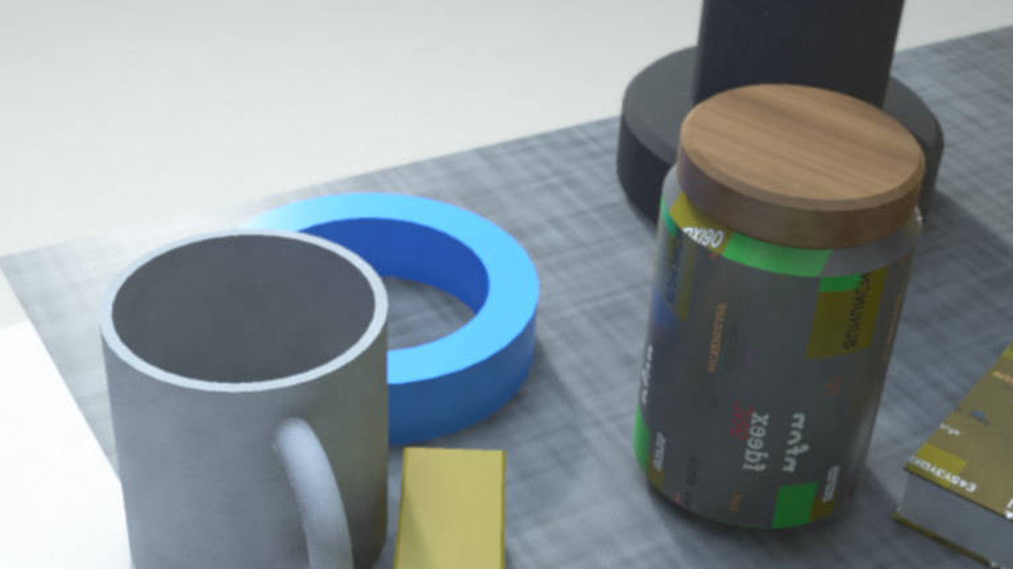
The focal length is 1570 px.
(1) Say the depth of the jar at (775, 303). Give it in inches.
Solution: 16
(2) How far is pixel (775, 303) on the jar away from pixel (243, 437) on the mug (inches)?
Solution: 5.4
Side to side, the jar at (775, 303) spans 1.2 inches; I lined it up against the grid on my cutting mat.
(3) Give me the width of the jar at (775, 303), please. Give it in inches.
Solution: 1.2
